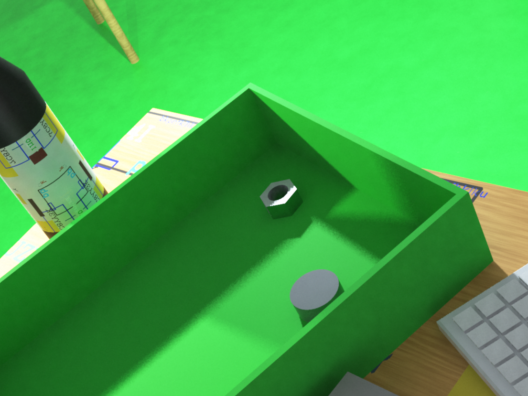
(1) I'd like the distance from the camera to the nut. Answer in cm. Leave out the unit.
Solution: 84.3
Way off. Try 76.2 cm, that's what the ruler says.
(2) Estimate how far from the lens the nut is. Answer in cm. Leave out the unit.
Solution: 76.2
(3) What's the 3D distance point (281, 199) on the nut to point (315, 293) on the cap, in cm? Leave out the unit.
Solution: 11.7
